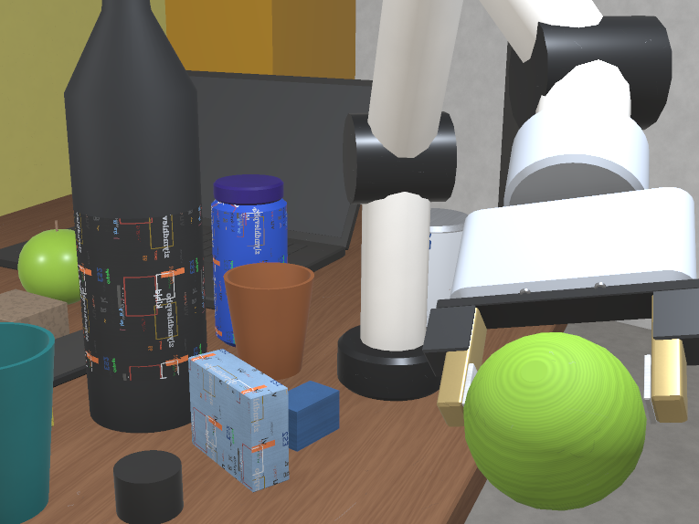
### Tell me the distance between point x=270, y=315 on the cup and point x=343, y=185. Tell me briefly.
410 mm or so.

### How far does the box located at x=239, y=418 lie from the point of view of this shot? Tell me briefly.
Maybe 570 mm.

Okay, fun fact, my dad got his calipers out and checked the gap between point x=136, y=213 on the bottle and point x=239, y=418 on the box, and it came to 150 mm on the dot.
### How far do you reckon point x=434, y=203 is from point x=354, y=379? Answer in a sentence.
It comes to 3152 mm.

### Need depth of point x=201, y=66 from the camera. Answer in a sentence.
It's 2663 mm away.

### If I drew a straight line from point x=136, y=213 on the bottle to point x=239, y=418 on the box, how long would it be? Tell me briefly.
150 mm

